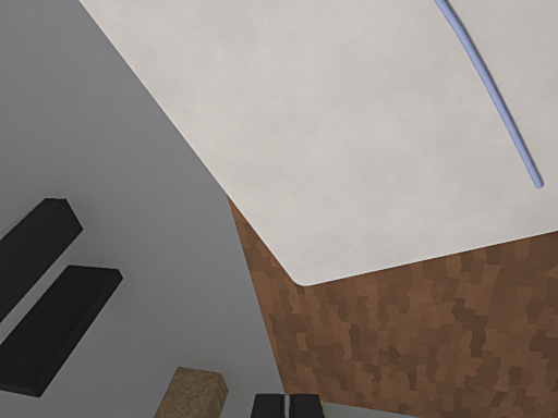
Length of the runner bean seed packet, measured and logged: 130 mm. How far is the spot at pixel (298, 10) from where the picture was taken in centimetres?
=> I'd estimate 32.2 centimeters.
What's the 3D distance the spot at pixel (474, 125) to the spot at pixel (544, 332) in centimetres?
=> My estimate is 26.2 centimeters.
